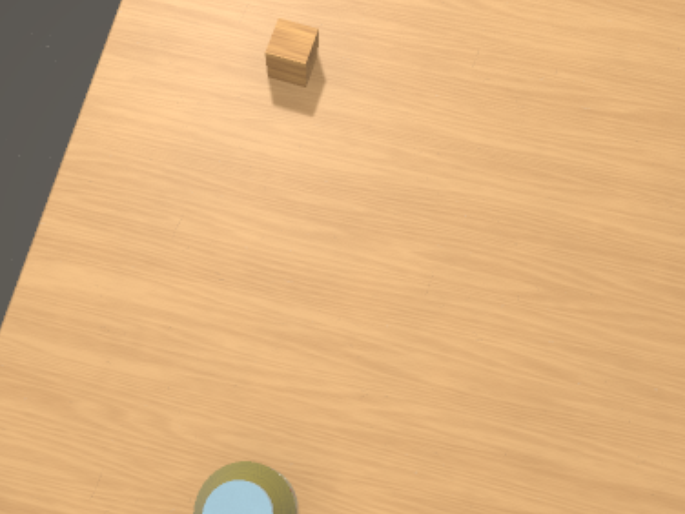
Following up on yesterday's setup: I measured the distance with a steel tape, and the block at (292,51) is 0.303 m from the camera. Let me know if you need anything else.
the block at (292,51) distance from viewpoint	0.303 m
